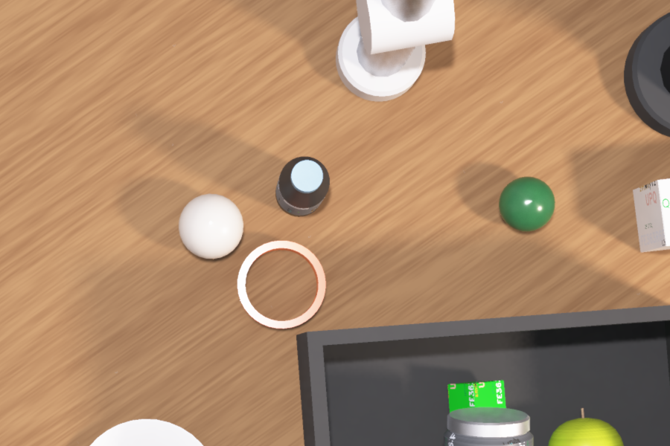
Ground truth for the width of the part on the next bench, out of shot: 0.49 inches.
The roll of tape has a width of 3.5 inches.
